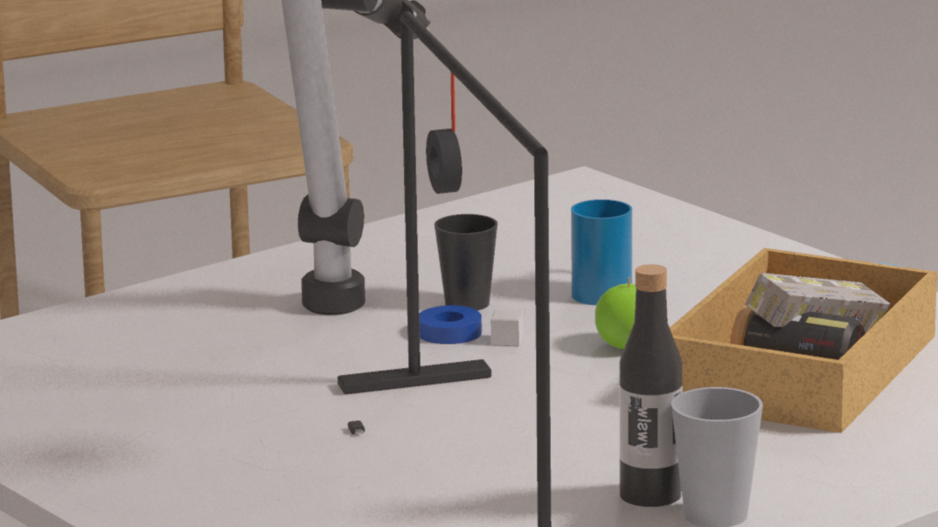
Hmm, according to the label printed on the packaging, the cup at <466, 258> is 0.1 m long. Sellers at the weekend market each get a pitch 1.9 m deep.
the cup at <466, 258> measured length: 0.1 m
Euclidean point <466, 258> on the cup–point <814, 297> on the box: 0.4 m
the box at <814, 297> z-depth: 3.2 m
